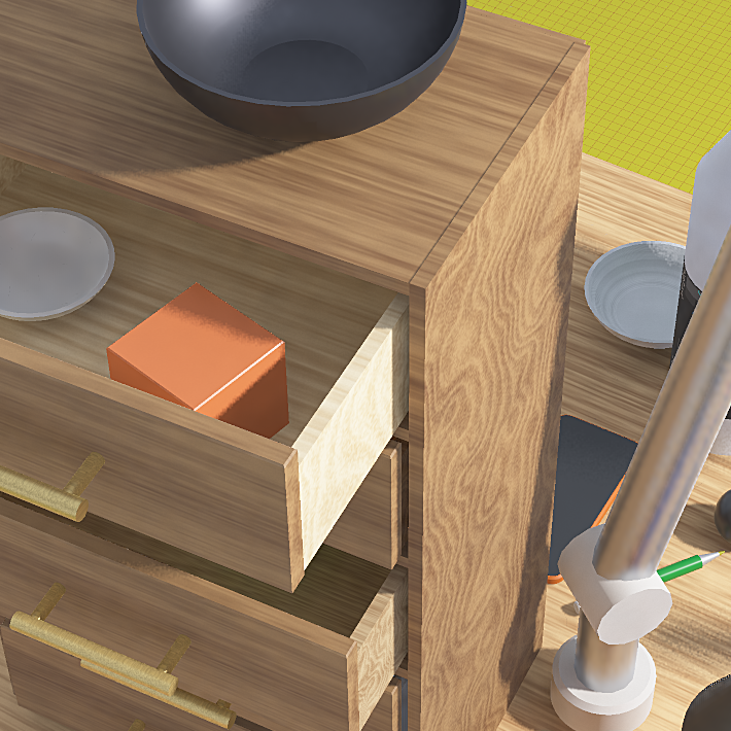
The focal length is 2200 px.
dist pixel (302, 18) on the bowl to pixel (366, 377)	8.6 in
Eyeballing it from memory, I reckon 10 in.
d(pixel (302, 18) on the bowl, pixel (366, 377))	8.6 in
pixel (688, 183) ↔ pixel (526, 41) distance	72.2 in
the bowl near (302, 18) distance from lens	44.5 in
